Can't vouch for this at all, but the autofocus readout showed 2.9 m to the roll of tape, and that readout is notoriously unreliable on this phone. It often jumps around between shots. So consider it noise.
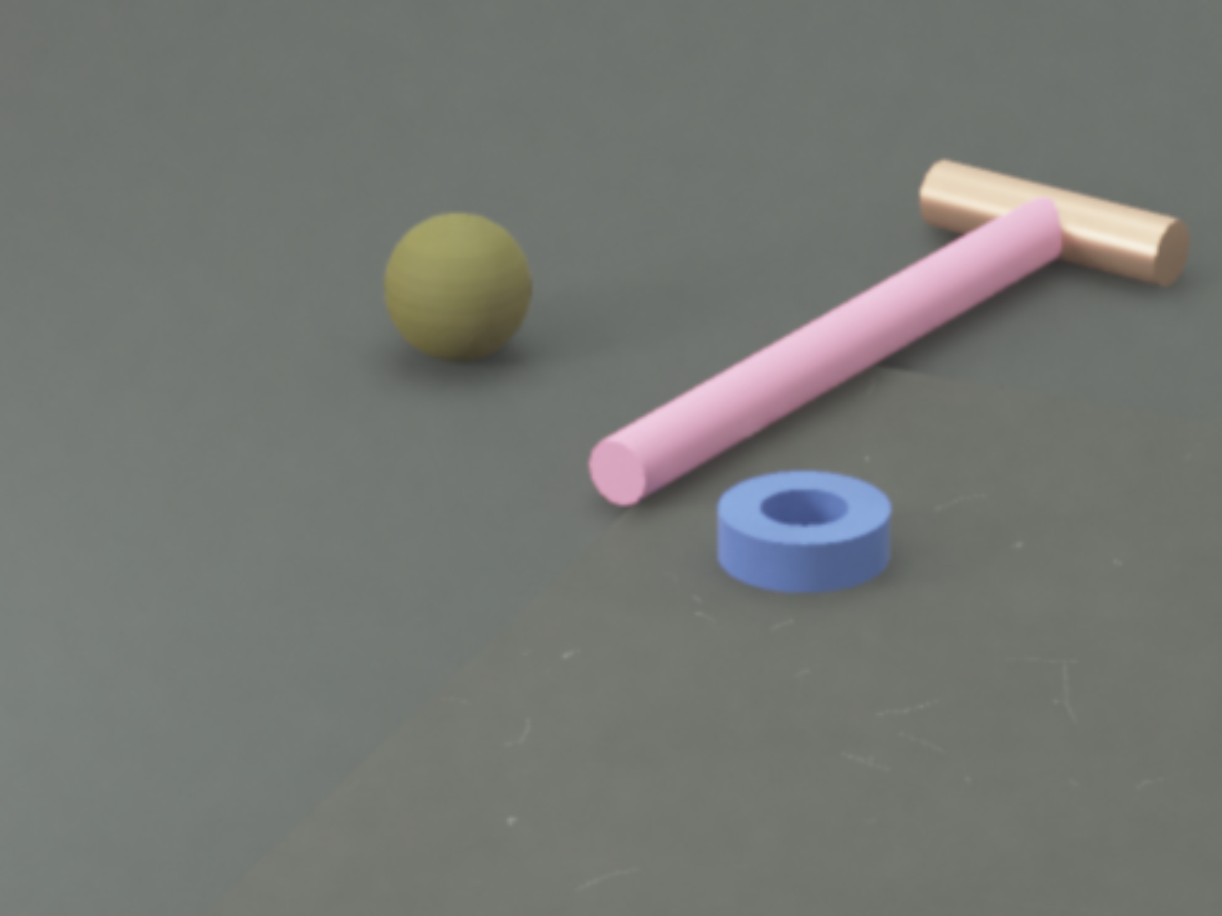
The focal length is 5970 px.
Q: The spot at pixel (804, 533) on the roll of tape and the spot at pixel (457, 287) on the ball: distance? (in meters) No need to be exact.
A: 0.2 m
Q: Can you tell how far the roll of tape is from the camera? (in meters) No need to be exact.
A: 2.1 m
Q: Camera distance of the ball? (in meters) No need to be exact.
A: 2.3 m
